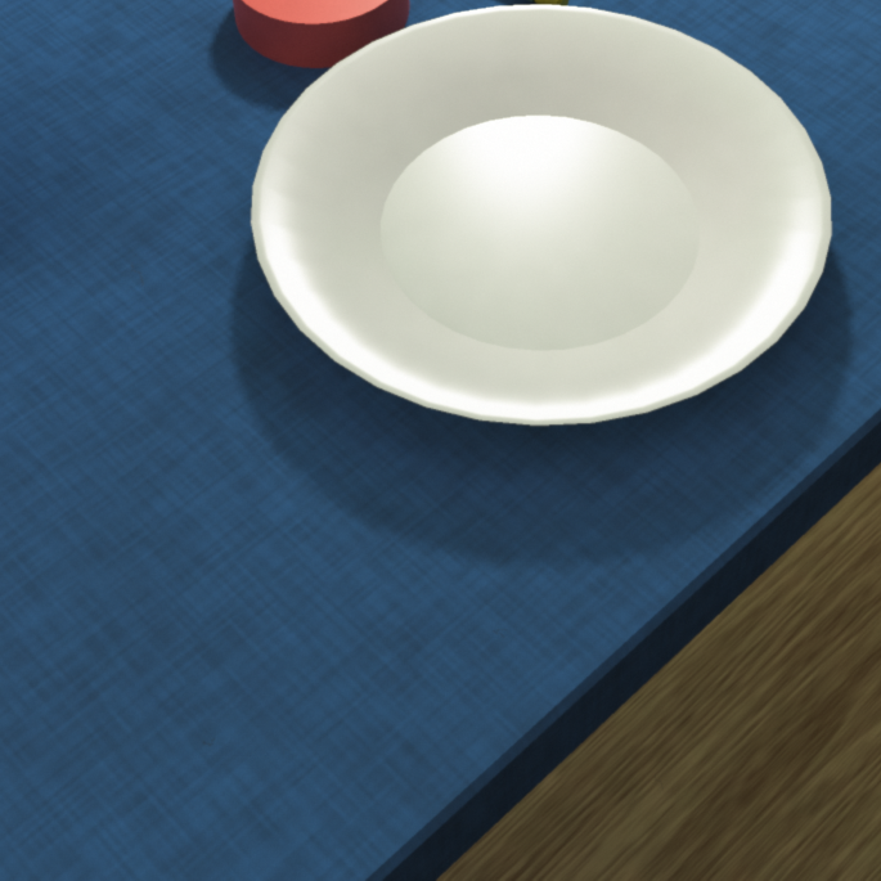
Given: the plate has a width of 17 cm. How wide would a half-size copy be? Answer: 8.5 cm
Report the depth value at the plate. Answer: Approximately 54.4 cm
